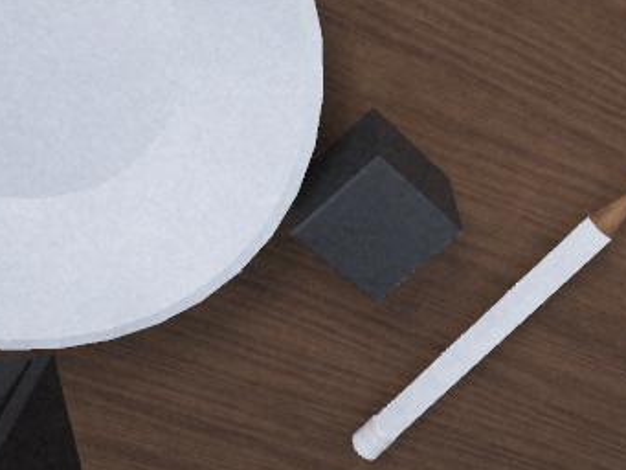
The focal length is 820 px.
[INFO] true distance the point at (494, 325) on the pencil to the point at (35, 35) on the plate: 135 mm.
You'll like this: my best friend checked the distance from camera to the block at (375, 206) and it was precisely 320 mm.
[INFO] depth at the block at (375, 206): 320 mm.
